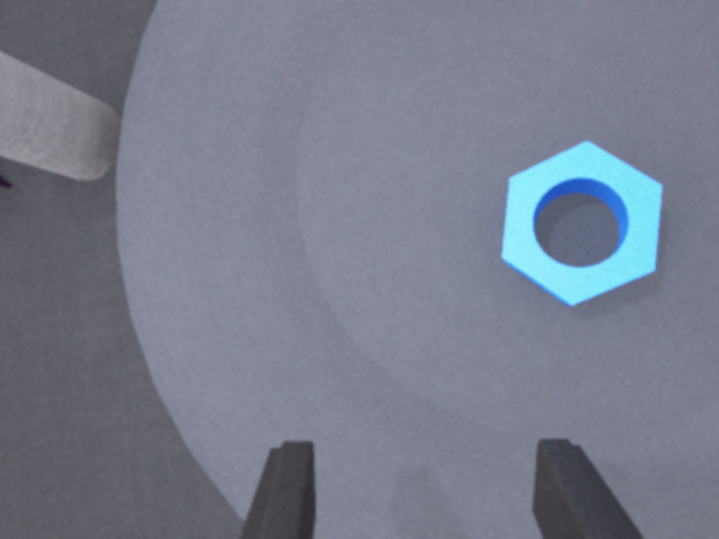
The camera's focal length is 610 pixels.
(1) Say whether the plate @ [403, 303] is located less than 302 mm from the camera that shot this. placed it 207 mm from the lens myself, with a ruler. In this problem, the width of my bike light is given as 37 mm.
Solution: yep
